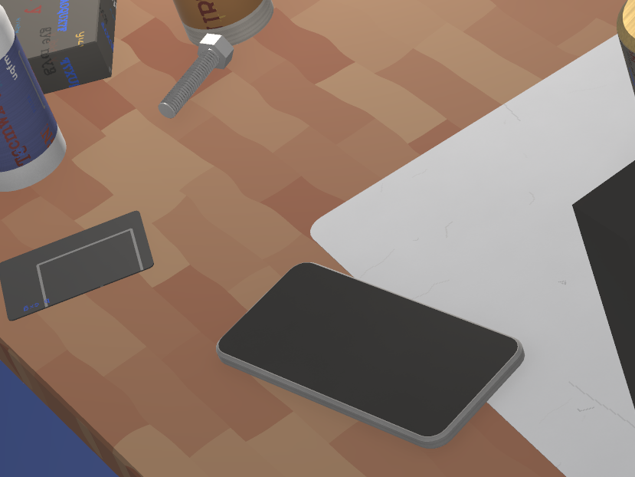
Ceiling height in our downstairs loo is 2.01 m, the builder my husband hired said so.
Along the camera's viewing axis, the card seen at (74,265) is 1.44 m out.
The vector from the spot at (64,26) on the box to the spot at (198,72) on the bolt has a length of 0.1 m.
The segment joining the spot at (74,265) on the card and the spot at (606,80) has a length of 0.31 m.
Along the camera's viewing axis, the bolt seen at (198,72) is 1.53 m out.
